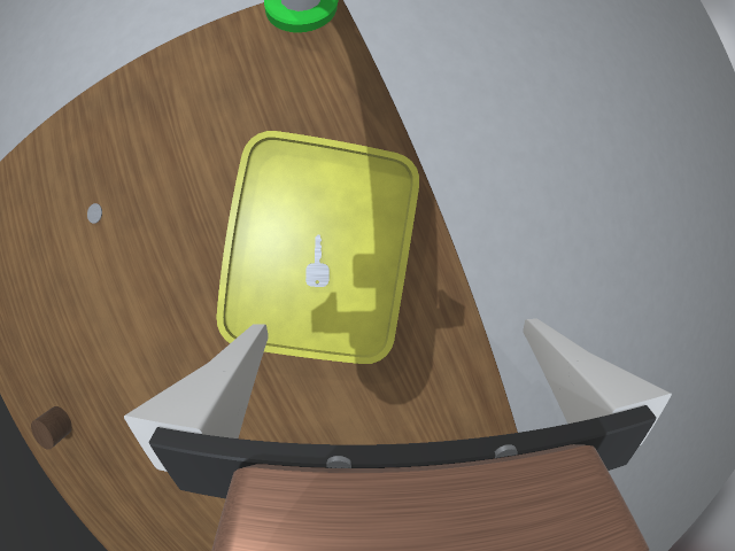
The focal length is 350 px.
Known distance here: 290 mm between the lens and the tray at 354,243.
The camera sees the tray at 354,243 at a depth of 290 mm.
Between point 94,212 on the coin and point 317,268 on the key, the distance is 223 mm.
